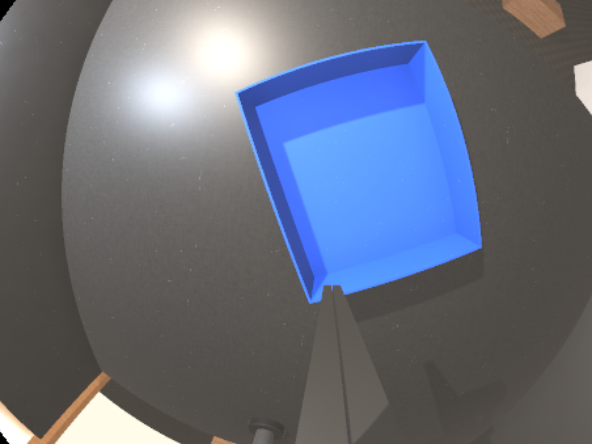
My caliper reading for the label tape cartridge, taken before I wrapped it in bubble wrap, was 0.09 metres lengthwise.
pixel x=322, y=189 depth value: 0.26 metres
